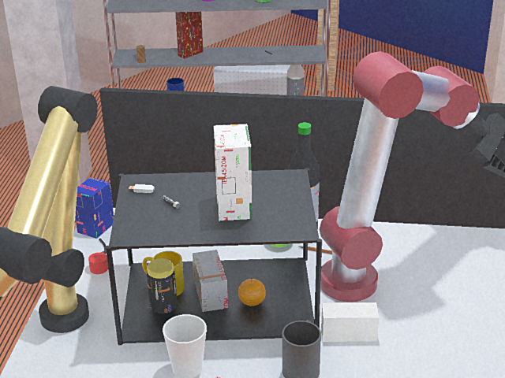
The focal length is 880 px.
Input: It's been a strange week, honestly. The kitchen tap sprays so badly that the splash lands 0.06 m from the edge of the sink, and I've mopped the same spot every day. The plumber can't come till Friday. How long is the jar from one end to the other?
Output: Approx. 0.12 m.
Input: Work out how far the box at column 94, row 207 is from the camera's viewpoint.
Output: Approx. 2.16 m.
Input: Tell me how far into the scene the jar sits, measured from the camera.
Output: Approx. 1.9 m.
